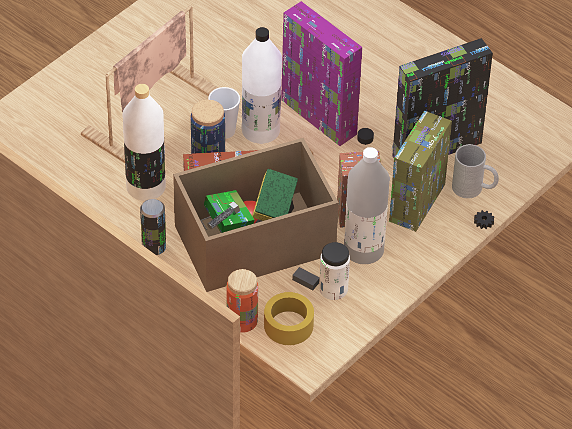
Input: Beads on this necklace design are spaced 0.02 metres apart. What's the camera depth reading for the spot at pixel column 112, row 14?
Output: 6.49 metres
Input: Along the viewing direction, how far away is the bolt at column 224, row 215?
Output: 4.89 metres
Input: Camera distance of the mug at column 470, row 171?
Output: 5.05 metres
